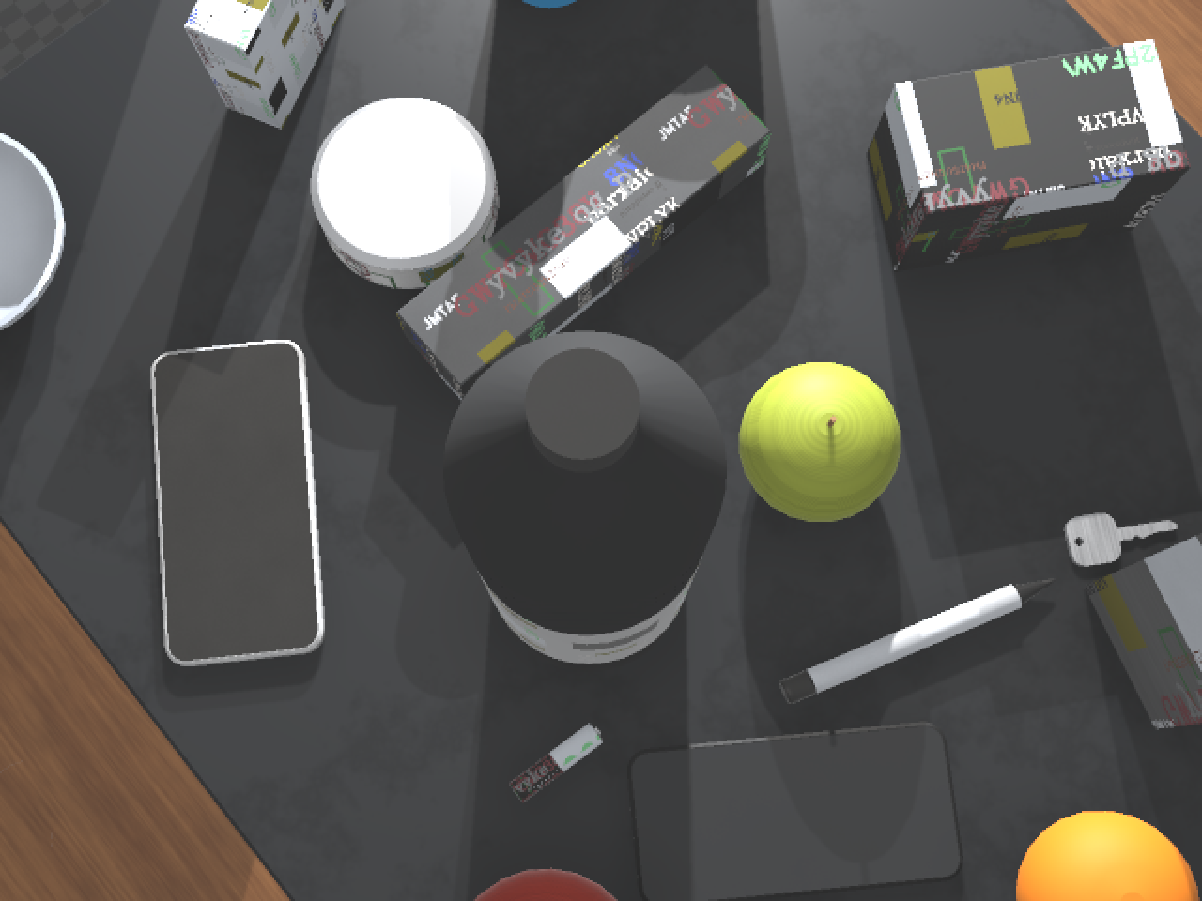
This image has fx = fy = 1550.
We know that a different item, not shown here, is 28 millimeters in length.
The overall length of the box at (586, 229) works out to 188 millimeters.
